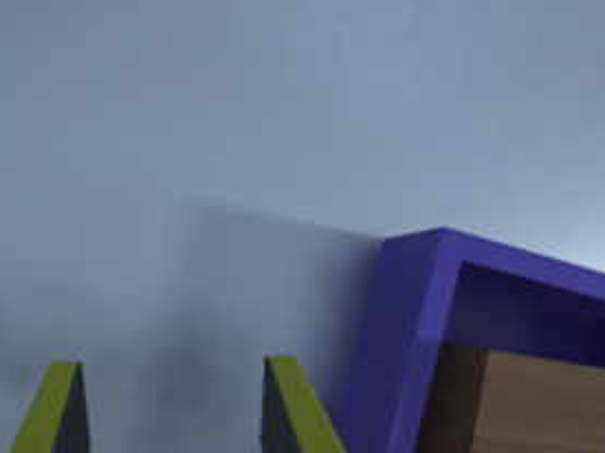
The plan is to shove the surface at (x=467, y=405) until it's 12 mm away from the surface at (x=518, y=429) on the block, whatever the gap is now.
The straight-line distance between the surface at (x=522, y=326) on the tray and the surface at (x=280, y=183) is 77 mm.
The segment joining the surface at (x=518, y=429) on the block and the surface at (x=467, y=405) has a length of 11 mm.
